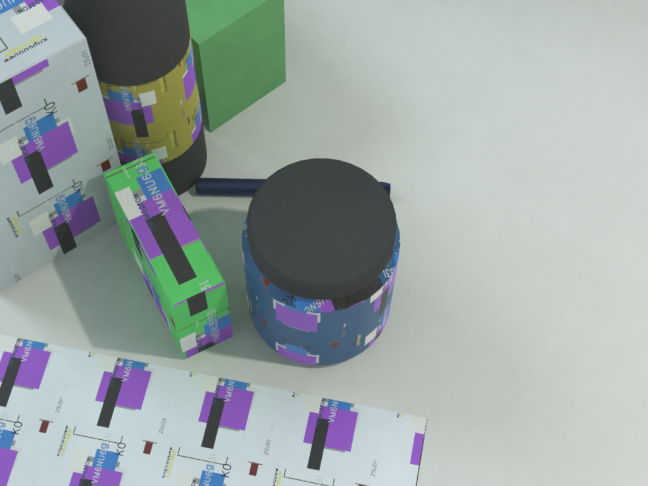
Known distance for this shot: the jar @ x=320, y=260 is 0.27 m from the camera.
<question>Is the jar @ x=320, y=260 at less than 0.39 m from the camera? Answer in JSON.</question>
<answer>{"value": true}</answer>
